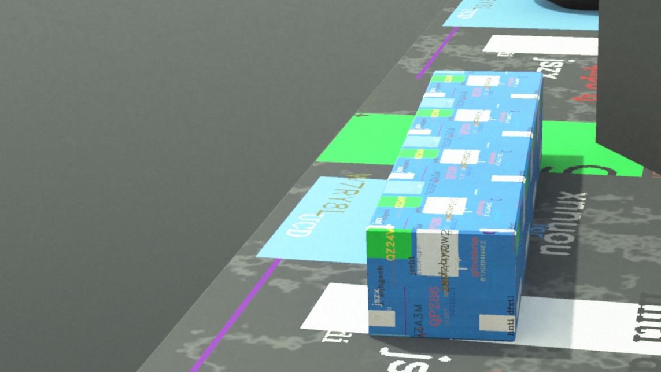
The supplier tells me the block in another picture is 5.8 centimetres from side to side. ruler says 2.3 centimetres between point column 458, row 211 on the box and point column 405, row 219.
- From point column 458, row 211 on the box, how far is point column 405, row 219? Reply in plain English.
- You said it's 2.3 centimetres.
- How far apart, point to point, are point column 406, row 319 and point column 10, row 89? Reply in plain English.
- It comes to 464.4 centimetres.
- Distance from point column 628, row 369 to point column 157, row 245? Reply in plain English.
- Straight line: 315.4 centimetres.
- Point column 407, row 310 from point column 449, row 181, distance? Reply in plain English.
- 6.9 centimetres
